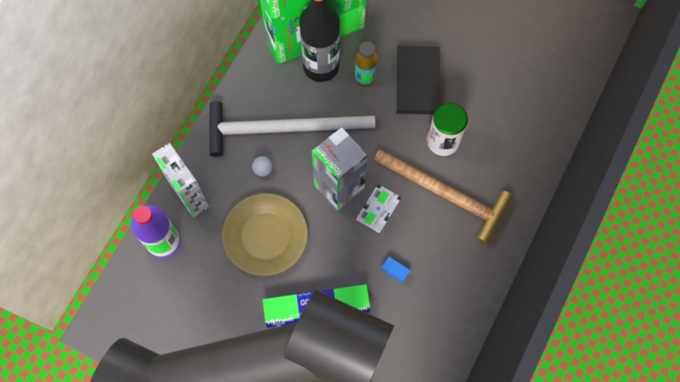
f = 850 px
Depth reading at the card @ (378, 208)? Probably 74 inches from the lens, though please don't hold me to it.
65.8 inches
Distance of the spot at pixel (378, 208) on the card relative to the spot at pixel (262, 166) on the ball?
9.5 inches
